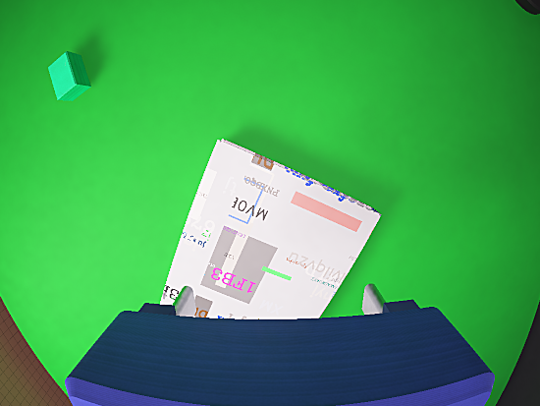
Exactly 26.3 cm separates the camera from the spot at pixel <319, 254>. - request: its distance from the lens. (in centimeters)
26.3
